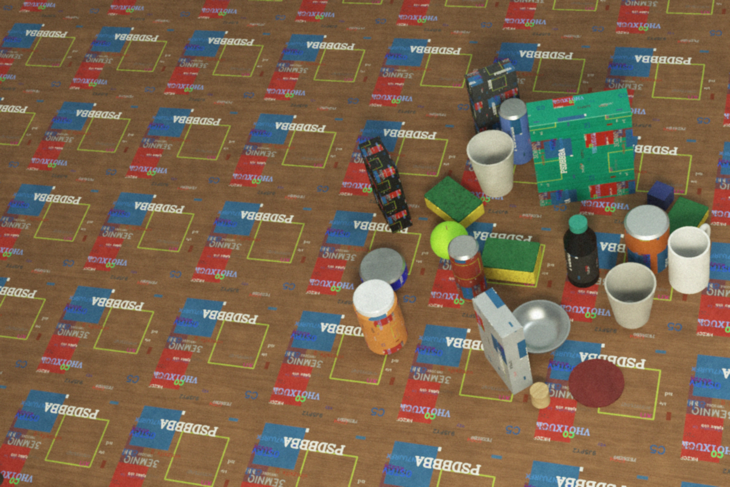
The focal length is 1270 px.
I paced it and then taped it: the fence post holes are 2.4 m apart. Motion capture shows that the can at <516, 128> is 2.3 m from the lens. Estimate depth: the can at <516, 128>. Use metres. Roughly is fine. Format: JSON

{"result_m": 2.3}

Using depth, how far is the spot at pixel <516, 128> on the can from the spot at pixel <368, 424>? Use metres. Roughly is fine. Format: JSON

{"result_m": 0.6}

